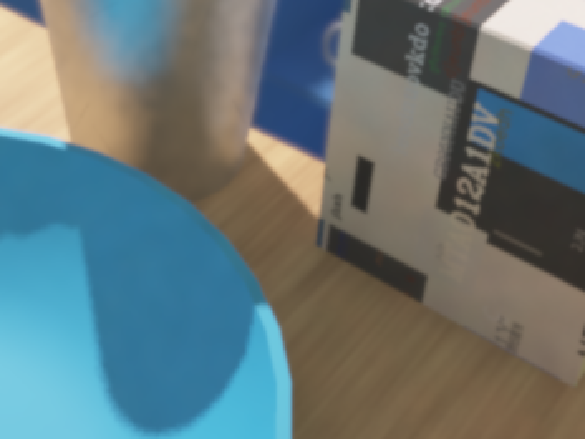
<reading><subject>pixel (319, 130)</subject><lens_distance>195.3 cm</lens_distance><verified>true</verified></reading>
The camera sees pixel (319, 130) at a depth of 195.3 cm.
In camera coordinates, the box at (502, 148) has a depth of 29.6 cm.
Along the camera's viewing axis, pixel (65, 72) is 34 cm out.
